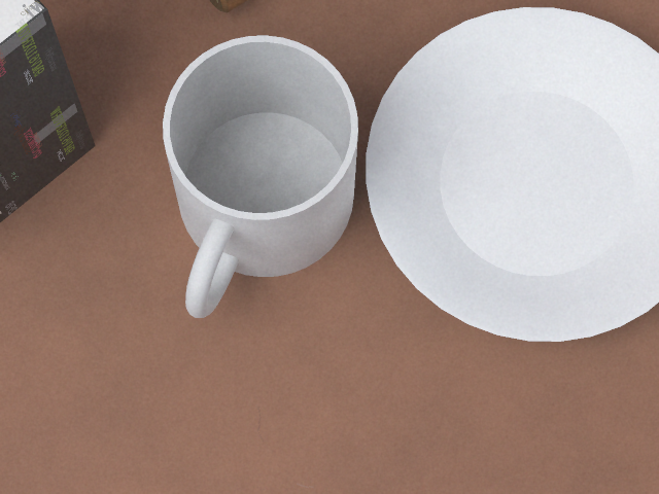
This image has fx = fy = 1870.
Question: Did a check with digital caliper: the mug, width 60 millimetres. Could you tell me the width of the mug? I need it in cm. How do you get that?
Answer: Real size ≈ 6.0 cm (from the question)
Answer: 6.0 cm
